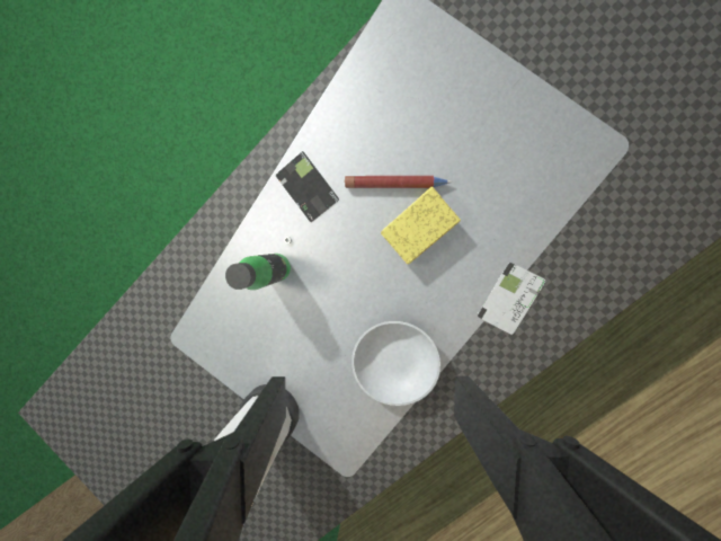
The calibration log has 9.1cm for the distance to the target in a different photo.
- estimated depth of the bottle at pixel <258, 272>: 33.7cm
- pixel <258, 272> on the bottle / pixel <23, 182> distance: 167.4cm
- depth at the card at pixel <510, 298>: 39.1cm
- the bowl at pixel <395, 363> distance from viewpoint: 41.6cm
